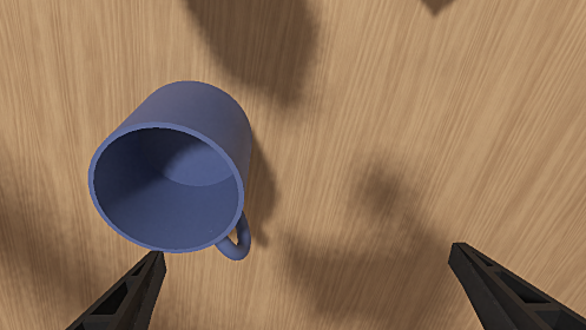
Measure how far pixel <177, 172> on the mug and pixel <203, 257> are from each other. approximately 90 mm
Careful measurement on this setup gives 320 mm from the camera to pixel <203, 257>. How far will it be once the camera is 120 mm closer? 200 mm
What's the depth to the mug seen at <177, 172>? approximately 273 mm
